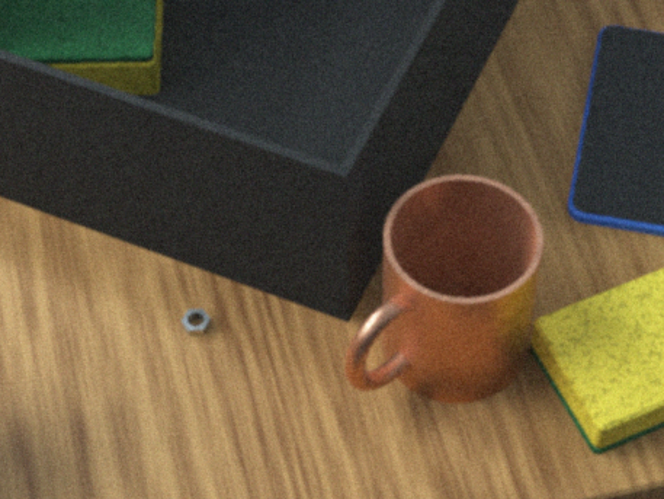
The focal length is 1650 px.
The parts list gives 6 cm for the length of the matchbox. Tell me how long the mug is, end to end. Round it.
11 cm
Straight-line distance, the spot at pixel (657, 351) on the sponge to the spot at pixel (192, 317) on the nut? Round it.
24 cm
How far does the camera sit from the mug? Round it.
85 cm
